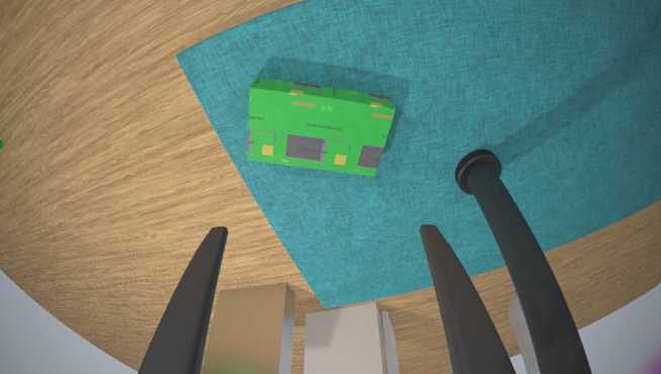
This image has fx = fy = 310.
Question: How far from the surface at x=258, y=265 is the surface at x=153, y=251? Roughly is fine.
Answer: 70 centimetres

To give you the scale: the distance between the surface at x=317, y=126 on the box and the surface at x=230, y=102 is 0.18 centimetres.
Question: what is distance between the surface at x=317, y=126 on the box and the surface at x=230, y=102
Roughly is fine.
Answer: 0.18 centimetres can't be right. It looks like about 14 centimetres.

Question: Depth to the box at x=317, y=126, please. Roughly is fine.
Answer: 42 centimetres

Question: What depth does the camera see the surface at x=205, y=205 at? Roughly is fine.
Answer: 148 centimetres

